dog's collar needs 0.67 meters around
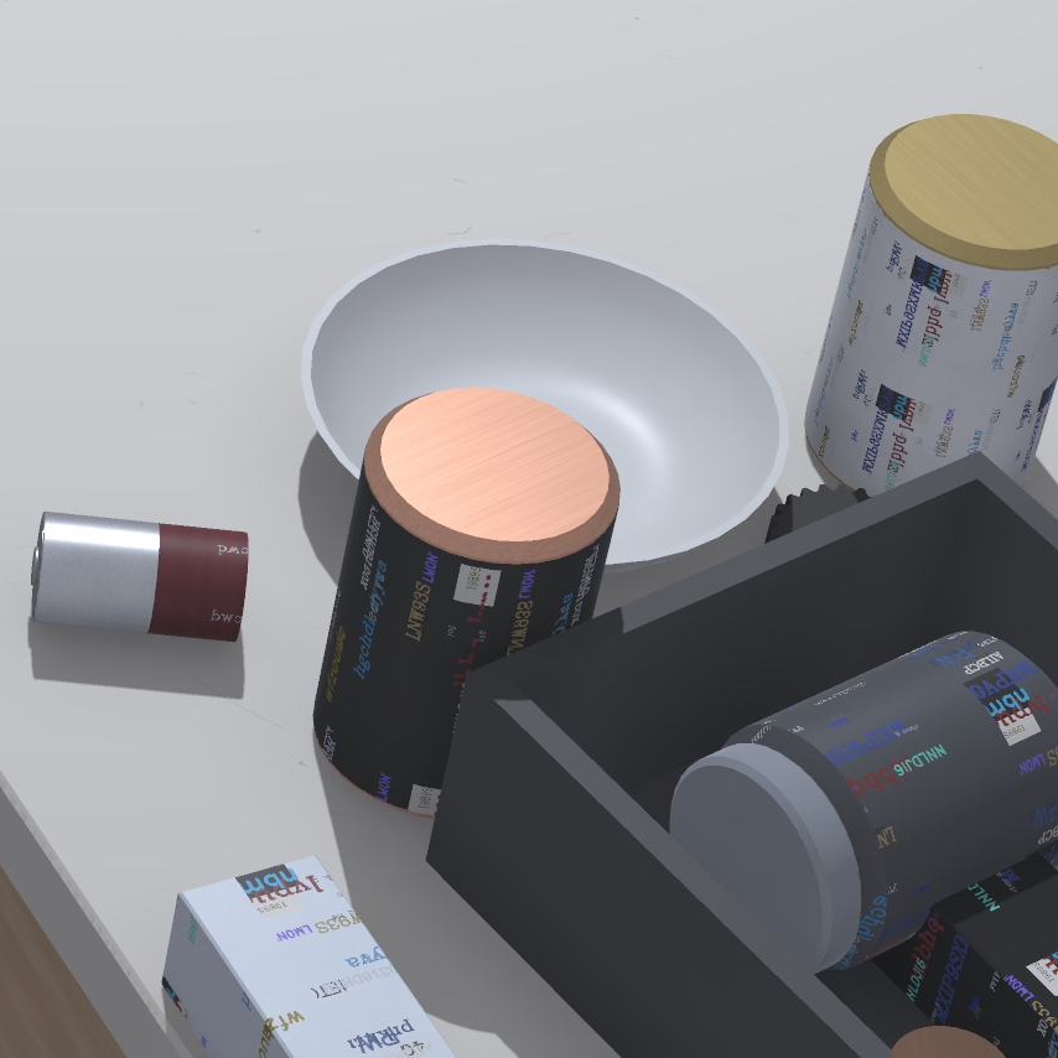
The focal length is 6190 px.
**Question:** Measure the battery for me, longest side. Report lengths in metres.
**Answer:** 0.06

